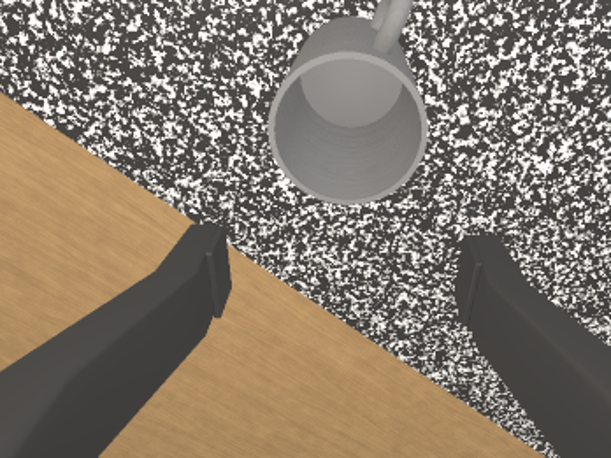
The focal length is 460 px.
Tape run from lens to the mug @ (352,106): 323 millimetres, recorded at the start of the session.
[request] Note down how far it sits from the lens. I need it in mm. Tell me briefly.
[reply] The depth of the mug @ (352,106) is 323 millimetres.
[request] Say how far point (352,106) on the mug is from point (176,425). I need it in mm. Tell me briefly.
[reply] The direct distance between point (352,106) on the mug and point (176,425) works out to 2107 millimetres.
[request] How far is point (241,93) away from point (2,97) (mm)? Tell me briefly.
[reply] The direct distance between point (241,93) and point (2,97) works out to 1334 millimetres.
